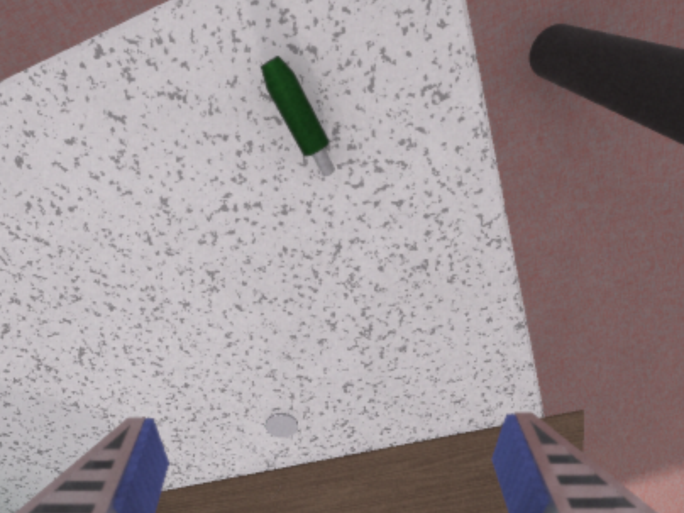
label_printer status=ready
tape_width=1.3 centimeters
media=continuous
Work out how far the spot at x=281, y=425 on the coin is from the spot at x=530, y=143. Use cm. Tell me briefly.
Close to 90.9 centimeters.
